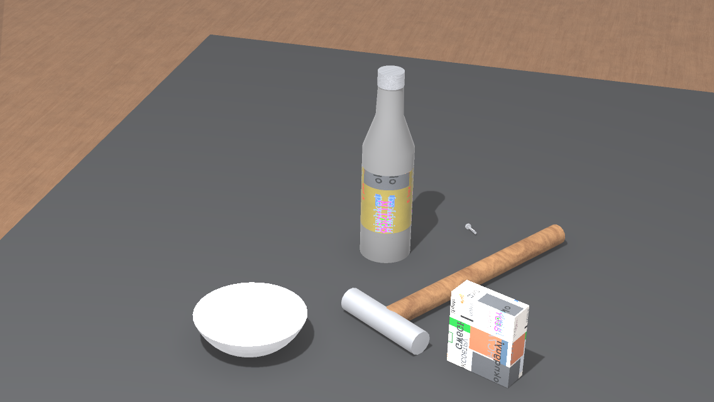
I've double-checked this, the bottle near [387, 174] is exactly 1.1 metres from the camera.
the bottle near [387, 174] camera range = 1.1 metres
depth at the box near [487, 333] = 0.97 metres
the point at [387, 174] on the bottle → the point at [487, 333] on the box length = 0.2 metres
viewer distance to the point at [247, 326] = 1.04 metres
